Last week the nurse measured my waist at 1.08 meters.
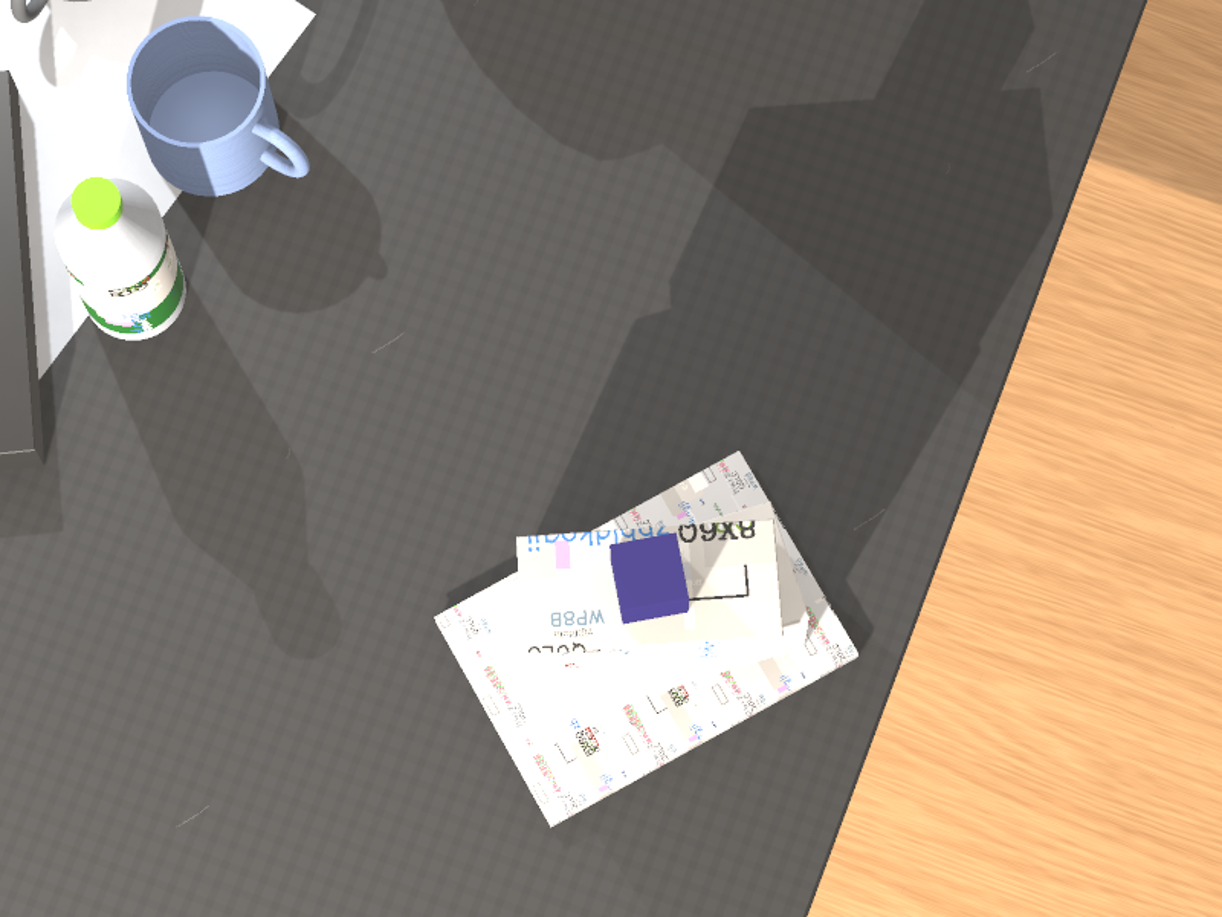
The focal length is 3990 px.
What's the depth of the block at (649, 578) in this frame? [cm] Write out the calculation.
Actual size ≈ 4.1 cm
Opposite edges: (616, 584), (684, 571)
Apparent size = √((684 − 616)² + (584 − 571)²) = 69 px
Depth = focal length × actual size / apparent size = 3990 × 4.1 / 69 = 237.1 cm
